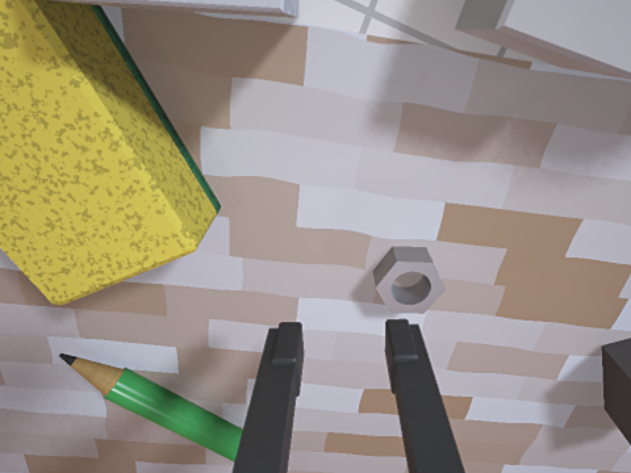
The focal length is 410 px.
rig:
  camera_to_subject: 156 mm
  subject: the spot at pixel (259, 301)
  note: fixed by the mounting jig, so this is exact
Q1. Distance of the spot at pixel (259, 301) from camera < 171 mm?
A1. yes

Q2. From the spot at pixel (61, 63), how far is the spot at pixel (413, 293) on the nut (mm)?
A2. It comes to 120 mm.

